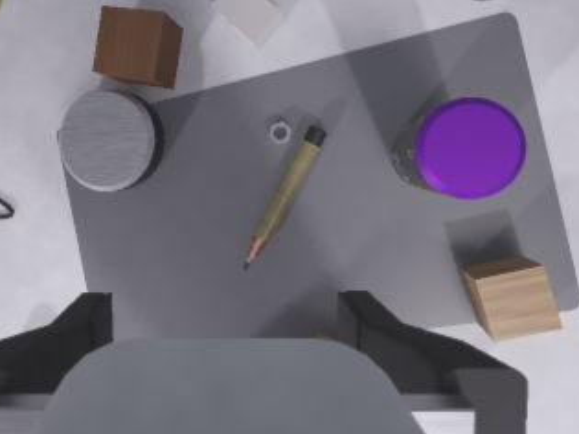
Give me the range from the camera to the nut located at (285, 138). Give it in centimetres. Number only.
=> 41.4
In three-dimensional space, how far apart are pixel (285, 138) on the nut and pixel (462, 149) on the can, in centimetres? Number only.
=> 16.2
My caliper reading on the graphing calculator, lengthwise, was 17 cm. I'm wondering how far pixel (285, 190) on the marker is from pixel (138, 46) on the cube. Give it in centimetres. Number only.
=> 15.8
